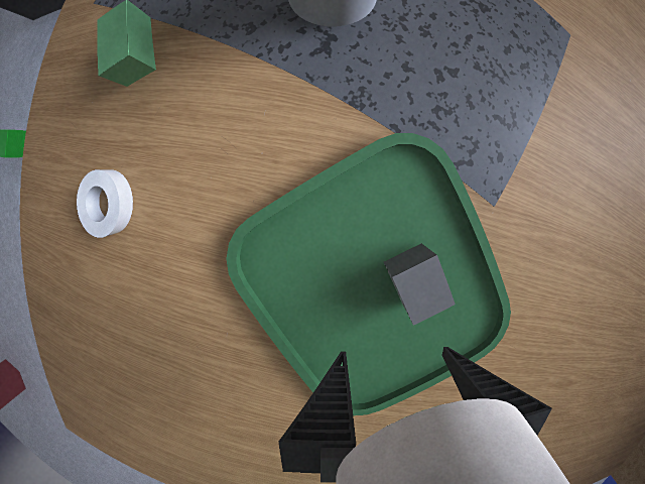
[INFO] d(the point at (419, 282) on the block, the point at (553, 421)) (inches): 13.6
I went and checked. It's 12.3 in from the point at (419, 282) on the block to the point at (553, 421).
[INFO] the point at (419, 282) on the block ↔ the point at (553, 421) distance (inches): 12.3
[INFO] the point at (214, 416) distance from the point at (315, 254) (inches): 7.8
